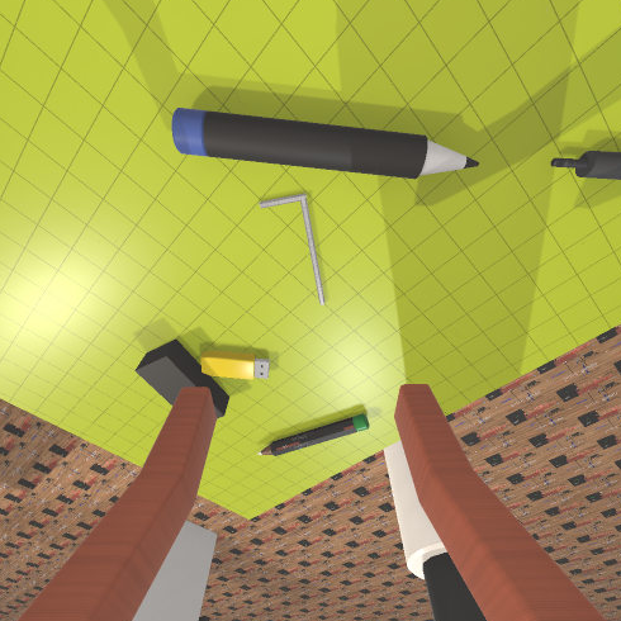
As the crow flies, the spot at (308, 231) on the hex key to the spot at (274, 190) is 25 mm.
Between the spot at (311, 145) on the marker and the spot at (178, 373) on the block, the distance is 145 mm.
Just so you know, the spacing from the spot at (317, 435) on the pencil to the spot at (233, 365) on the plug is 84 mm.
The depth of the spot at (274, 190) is 156 mm.
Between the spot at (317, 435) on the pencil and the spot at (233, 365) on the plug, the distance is 84 mm.
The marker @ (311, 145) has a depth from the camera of 131 mm.
